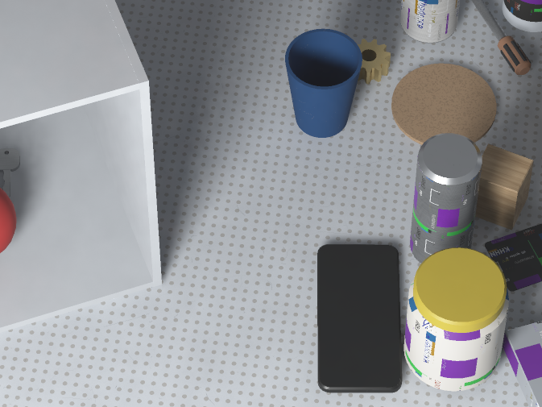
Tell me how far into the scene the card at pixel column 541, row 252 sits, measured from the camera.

About 2.02 meters

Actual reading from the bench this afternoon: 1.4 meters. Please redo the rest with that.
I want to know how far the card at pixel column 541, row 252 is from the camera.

1.4 meters

